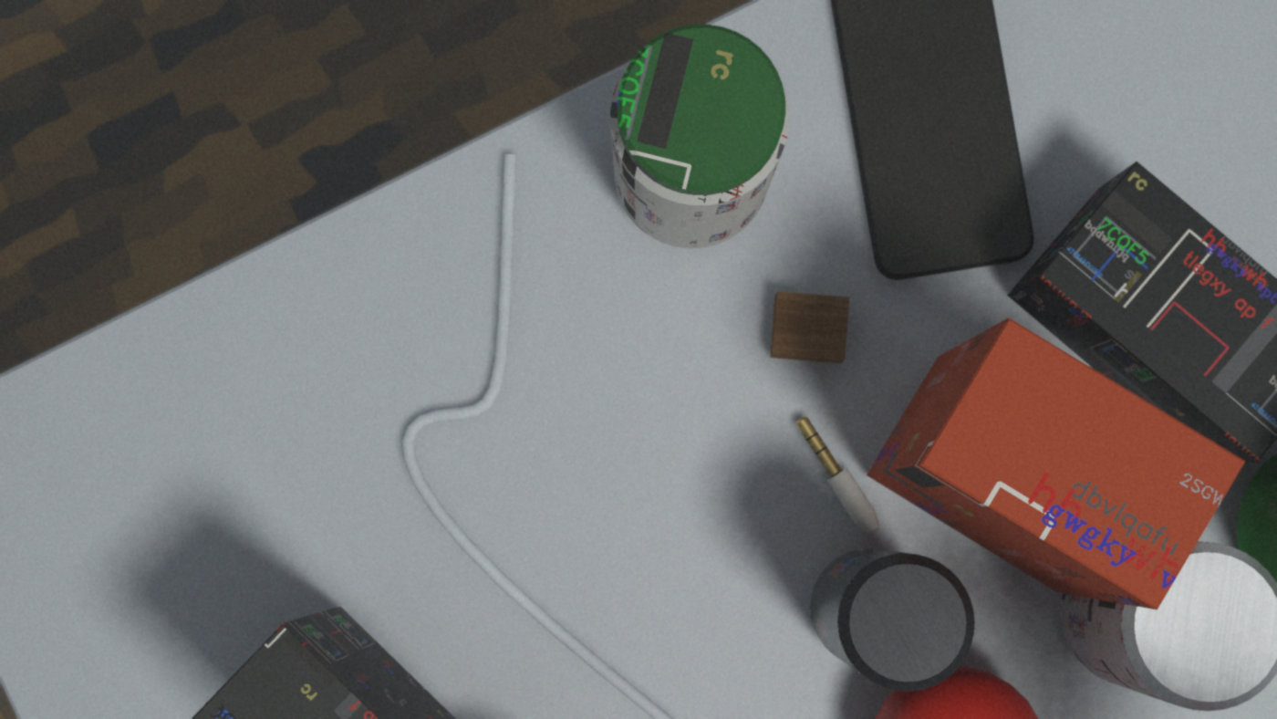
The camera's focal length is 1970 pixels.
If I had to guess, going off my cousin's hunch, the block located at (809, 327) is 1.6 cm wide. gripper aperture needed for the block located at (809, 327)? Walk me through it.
Distance from the camera ≈ 88.3 cm
Opposite edges: (772, 324), (847, 330)
Apparent size = √((847 − 772)² + (330 − 324)²) = 75 px
True size = distance from the camera × apparent size ÷ focal length = 88.3 × 75 ÷ 1970 = 3.4 cm
